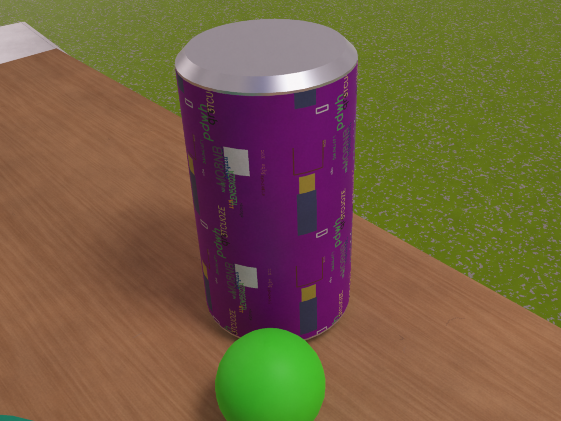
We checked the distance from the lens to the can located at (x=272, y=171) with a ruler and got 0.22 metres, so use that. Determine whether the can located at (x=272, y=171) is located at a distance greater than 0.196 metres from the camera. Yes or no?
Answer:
yes
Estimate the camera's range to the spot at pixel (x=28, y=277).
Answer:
The camera is 0.317 metres from the spot at pixel (x=28, y=277).
